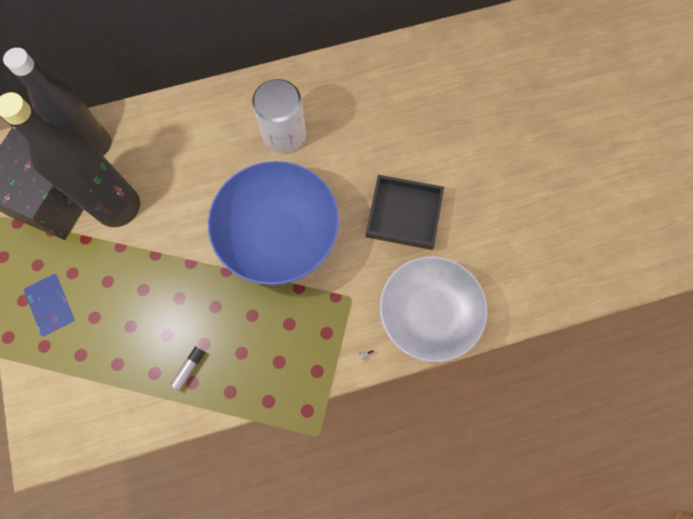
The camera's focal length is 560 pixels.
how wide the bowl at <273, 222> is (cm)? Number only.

19.6

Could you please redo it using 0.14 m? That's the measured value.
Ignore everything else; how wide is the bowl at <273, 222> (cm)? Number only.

14

